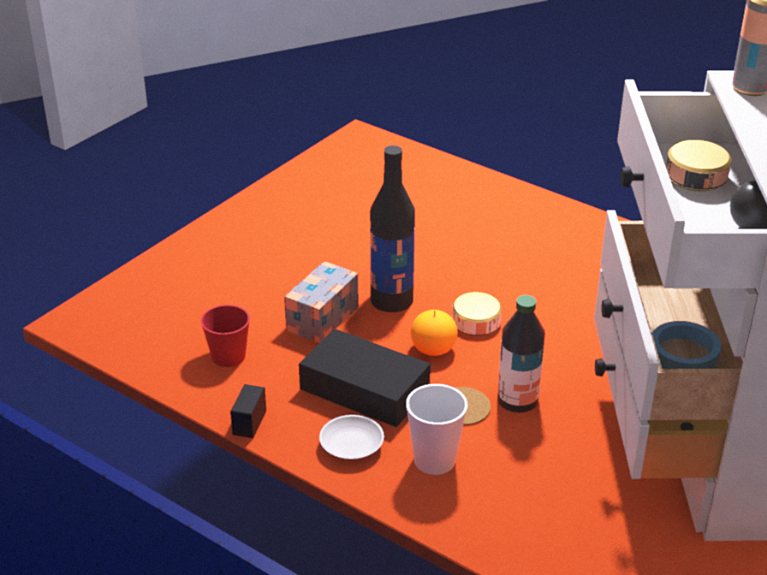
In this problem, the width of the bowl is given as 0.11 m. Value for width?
0.11 m

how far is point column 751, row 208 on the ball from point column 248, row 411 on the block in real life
about 0.91 m

